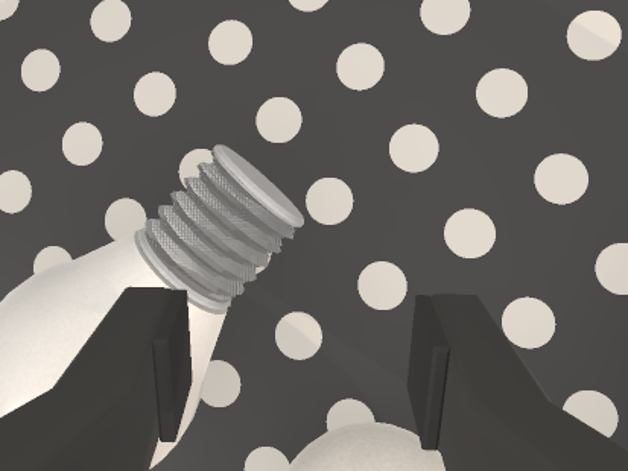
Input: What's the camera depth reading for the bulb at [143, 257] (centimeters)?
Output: The depth of the bulb at [143, 257] is 11.3 centimeters.
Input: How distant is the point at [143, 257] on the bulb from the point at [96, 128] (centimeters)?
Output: Measured point to point, the point at [143, 257] on the bulb and the point at [96, 128] are 5.6 centimeters apart.
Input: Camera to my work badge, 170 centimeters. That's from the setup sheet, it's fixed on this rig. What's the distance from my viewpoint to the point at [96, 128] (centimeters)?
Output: The point at [96, 128] is at a depth of 15.1 centimeters.
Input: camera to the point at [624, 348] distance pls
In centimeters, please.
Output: The range from the camera to the point at [624, 348] is 13.7 centimeters.
